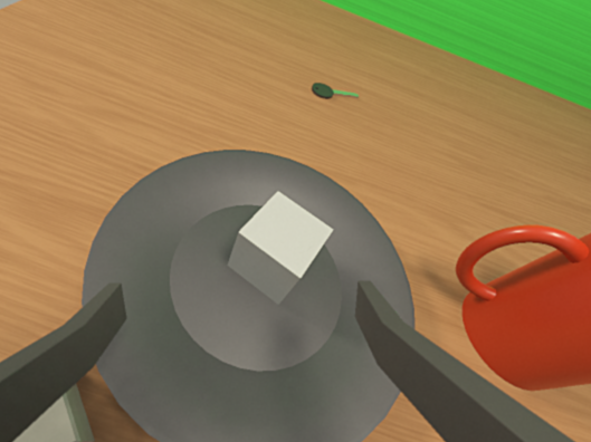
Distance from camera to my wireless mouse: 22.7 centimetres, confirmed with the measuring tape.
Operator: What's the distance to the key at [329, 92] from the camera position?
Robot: Roughly 35.4 centimetres from the viewpoint.
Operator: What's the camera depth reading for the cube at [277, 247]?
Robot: It's about 16.7 centimetres away.
